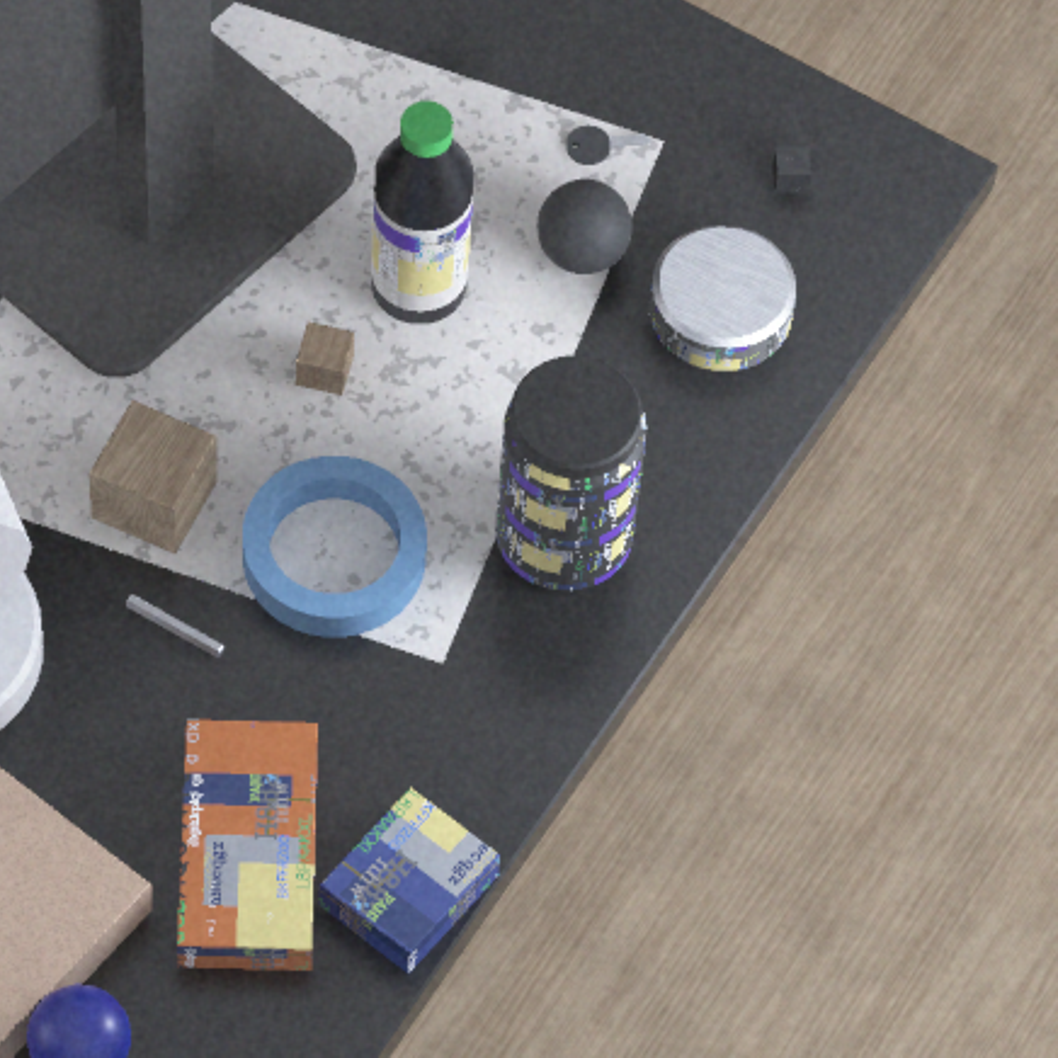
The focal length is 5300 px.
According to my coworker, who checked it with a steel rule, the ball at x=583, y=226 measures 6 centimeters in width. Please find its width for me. 6 centimeters.
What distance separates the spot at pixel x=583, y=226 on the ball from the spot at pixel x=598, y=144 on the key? About 11 centimeters.
